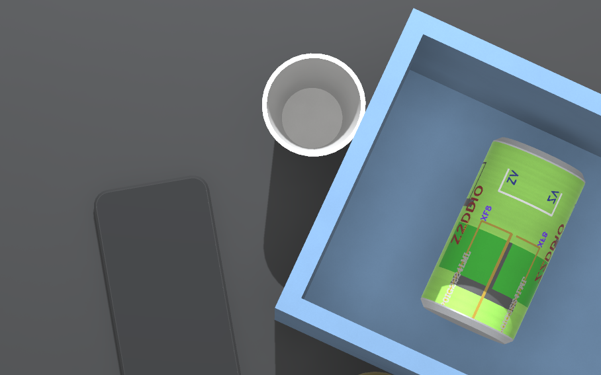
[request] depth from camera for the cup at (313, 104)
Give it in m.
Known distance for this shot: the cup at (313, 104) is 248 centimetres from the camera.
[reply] The depth is 2.48 m.
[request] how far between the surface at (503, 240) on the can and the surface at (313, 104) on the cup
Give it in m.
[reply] I get 0.17 m.
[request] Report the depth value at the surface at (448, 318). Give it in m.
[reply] The depth is 2.44 m.
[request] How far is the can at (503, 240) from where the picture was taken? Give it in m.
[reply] 2.41 m.
